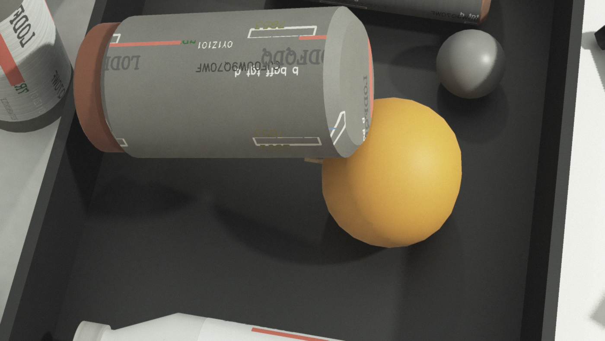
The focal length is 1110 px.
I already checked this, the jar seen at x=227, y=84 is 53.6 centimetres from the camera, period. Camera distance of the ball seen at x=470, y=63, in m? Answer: 0.644 m.
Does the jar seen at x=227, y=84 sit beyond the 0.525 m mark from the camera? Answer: yes
